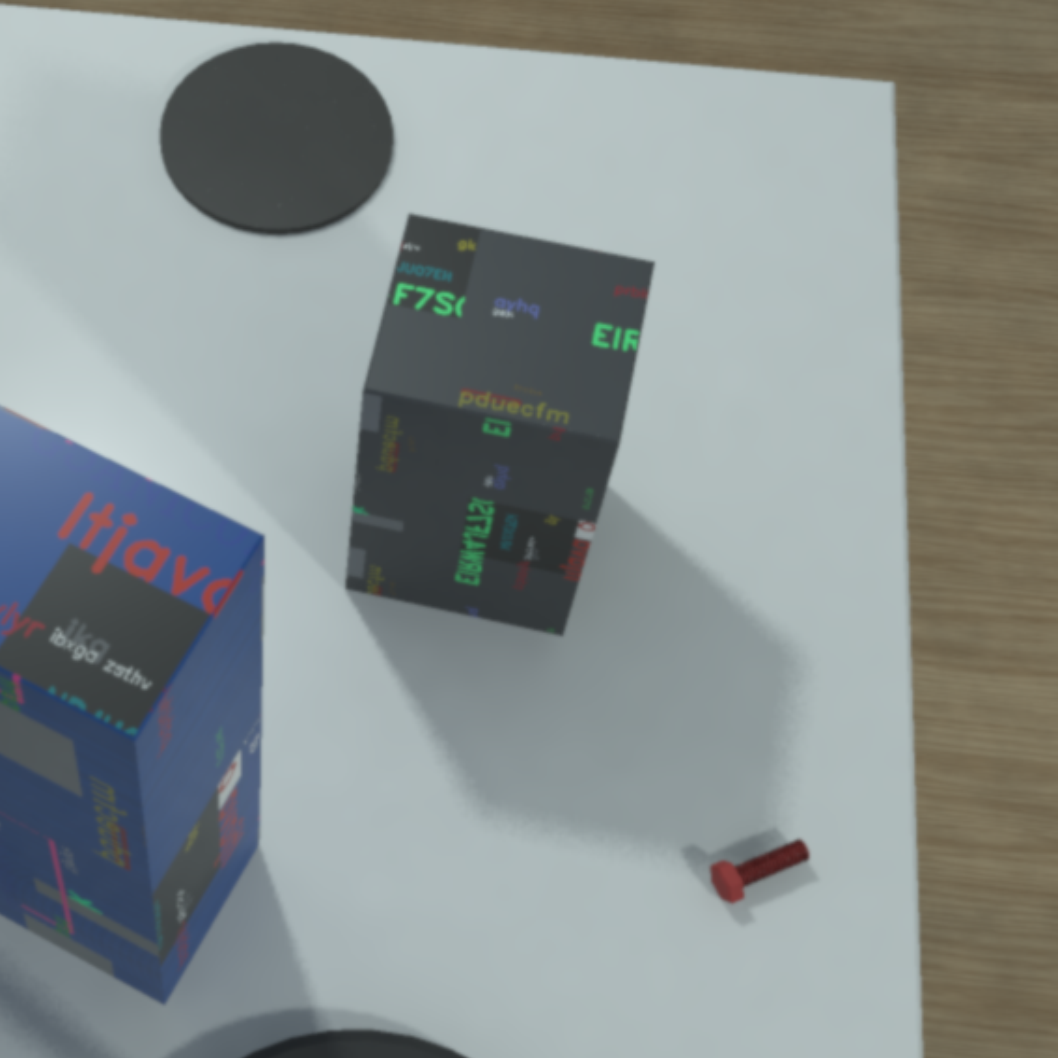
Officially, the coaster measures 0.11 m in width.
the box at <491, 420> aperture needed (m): 0.093
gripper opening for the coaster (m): 0.11
